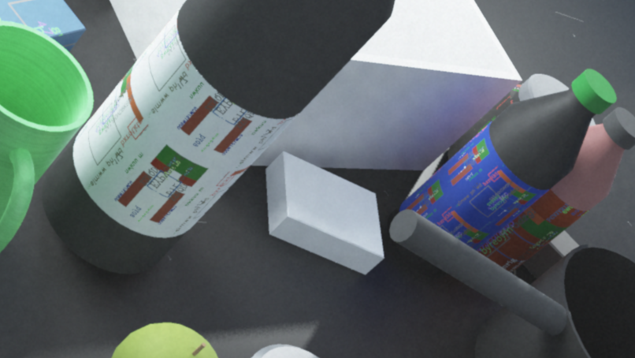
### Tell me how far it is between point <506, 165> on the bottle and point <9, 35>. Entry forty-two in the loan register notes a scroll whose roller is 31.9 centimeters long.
37.6 centimeters

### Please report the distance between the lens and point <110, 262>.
75.4 centimeters

